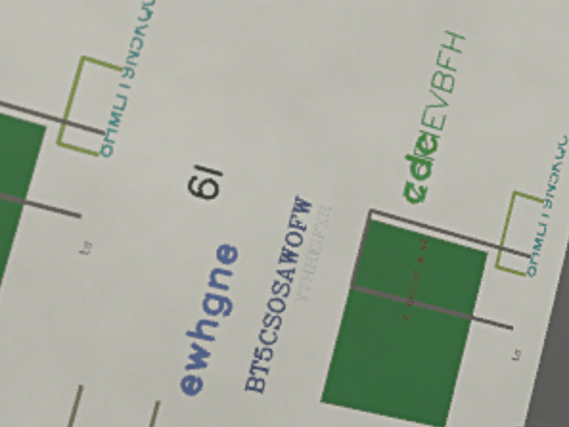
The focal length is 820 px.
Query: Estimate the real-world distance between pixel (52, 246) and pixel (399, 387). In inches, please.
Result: Roughly 4.4 inches.
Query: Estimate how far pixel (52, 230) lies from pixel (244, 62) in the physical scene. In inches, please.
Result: Roughly 2.8 inches.
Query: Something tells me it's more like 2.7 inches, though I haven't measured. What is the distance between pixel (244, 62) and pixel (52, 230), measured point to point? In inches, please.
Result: Roughly 2.8 inches.
